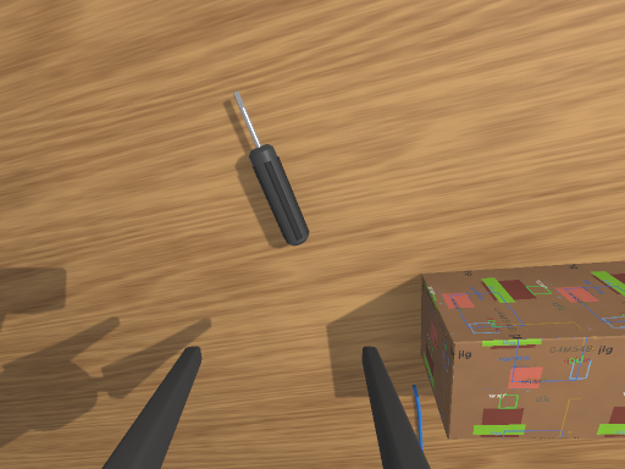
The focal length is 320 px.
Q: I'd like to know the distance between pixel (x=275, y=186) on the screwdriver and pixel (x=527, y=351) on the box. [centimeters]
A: 17.8 cm.
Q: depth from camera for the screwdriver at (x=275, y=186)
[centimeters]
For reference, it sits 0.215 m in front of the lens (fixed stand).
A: 21.5 cm.
